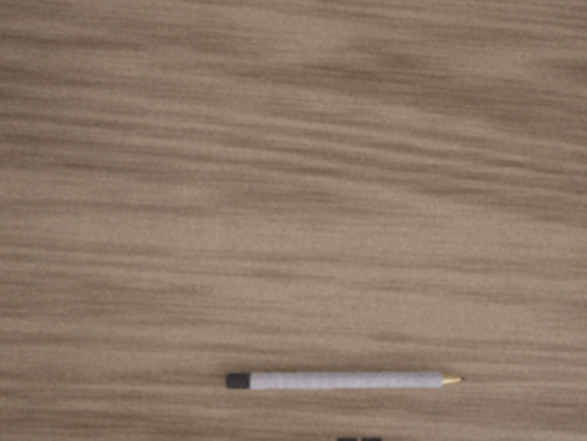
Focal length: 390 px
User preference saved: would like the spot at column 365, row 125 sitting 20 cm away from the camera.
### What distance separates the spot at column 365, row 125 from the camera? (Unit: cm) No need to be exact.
26

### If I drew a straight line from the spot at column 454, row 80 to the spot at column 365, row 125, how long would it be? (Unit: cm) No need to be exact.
7

